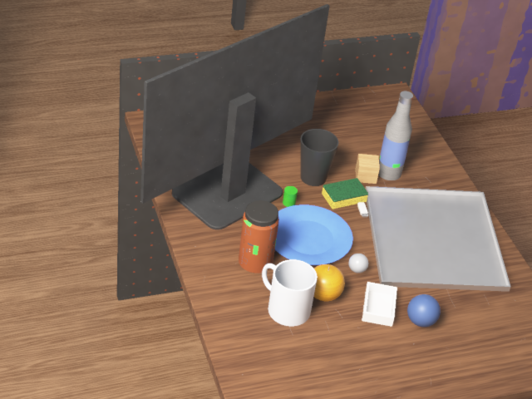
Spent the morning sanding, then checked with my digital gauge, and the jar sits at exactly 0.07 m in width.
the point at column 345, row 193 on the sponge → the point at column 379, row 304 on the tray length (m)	0.32
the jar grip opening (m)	0.07
